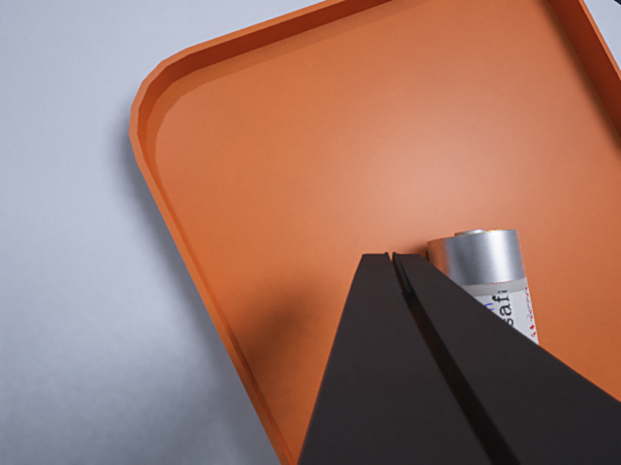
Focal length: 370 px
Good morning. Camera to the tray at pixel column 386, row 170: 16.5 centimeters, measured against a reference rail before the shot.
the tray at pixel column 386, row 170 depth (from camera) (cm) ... 16.5
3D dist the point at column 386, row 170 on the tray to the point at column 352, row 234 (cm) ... 3.3
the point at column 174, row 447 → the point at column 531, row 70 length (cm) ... 23.2
